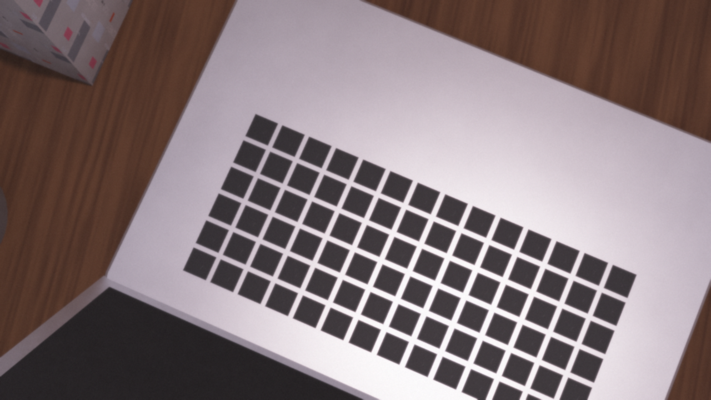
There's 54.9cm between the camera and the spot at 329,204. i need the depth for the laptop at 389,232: 54.6cm
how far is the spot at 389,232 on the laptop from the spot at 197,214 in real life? 9.7cm
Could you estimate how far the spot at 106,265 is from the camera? 55.5cm
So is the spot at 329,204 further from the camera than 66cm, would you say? no
